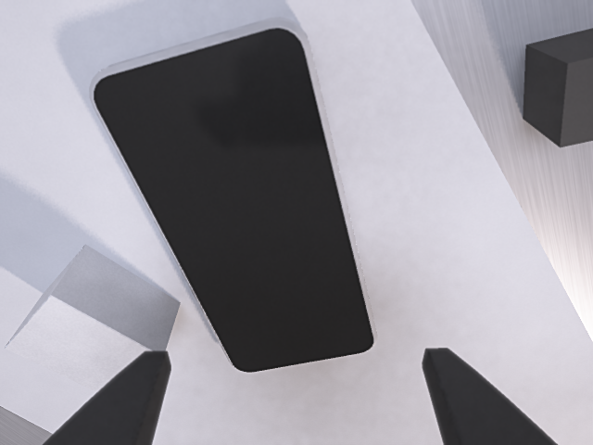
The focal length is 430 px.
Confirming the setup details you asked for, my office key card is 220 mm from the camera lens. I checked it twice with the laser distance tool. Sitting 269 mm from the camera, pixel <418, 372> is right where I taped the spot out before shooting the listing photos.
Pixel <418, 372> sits 269 mm from the camera.
